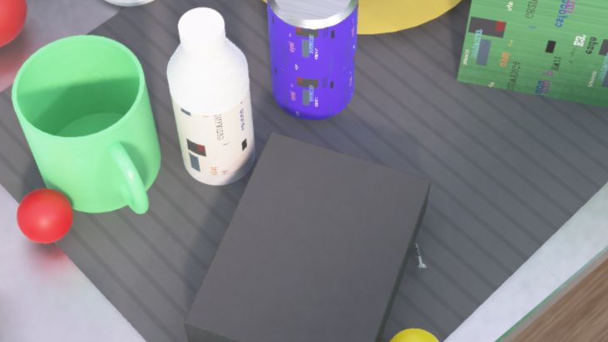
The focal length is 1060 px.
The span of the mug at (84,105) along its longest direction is 13 cm.
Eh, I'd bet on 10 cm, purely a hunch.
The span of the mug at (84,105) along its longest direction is 13 cm.
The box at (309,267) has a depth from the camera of 72.1 cm.
